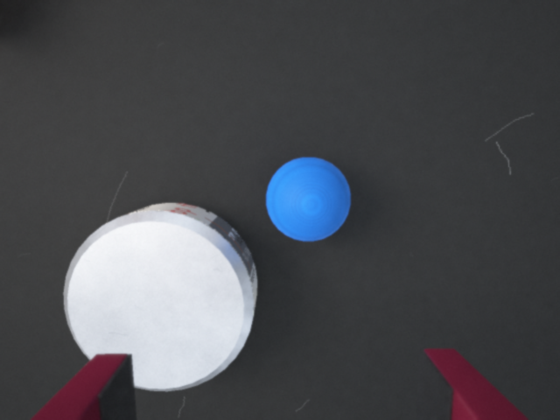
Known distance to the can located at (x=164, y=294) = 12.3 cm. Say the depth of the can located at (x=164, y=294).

12.3 cm

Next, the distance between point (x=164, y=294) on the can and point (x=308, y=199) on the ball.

5.8 cm

